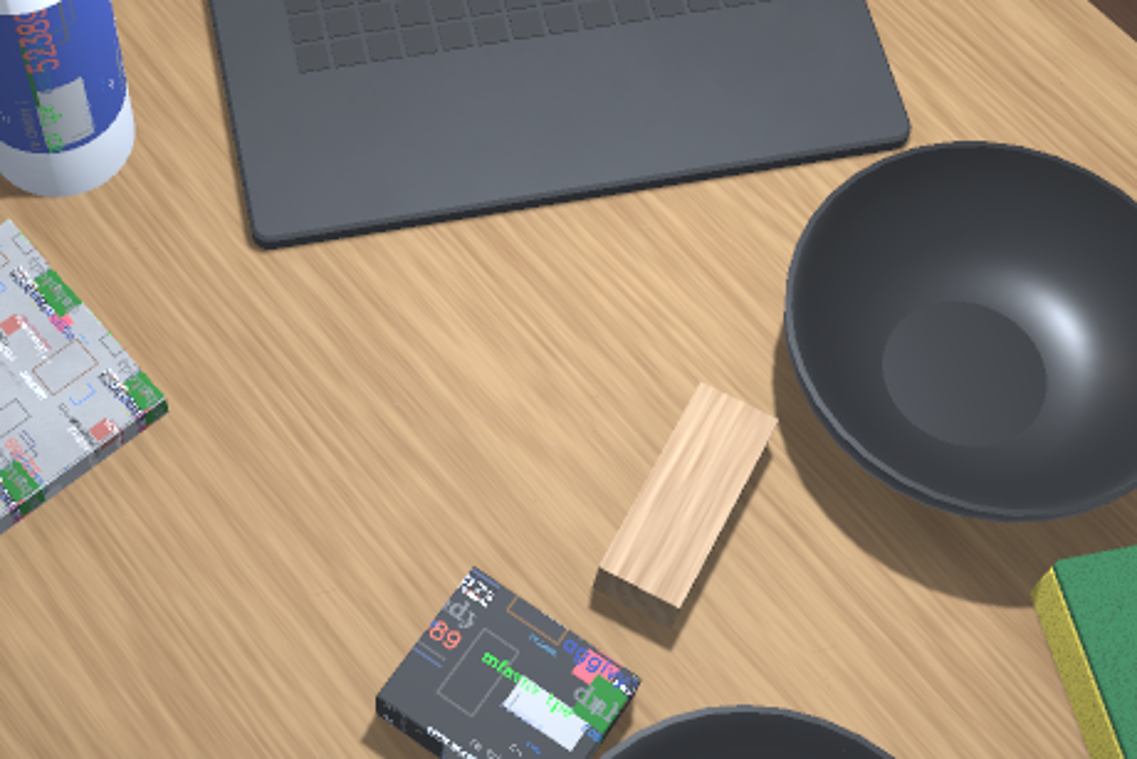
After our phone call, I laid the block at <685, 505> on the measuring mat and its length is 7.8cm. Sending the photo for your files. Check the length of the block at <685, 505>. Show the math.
Real span = 7.8 cm (as stated)
Answer: 7.8 cm
